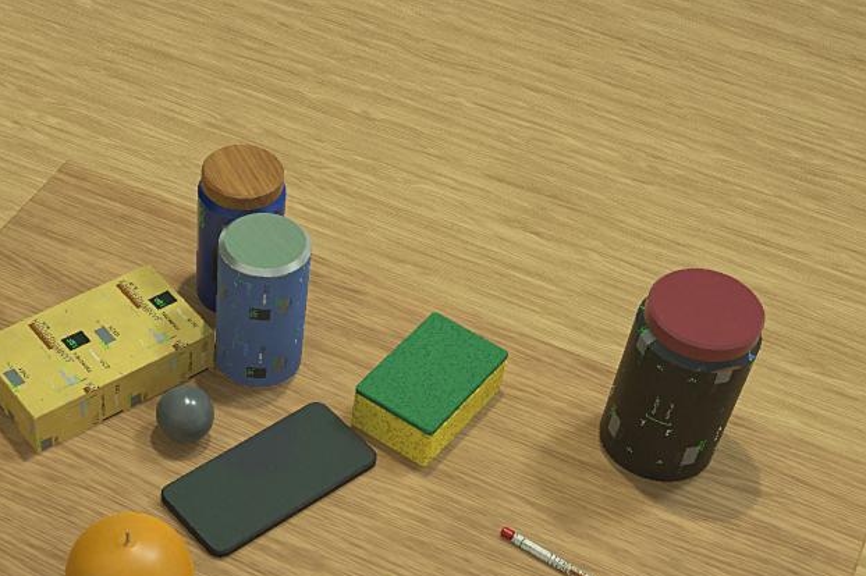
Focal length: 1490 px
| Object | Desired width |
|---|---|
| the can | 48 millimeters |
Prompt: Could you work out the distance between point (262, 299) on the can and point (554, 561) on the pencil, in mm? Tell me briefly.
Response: Straight line: 273 millimeters.

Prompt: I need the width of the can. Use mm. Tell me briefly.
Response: Something like 63 millimeters.

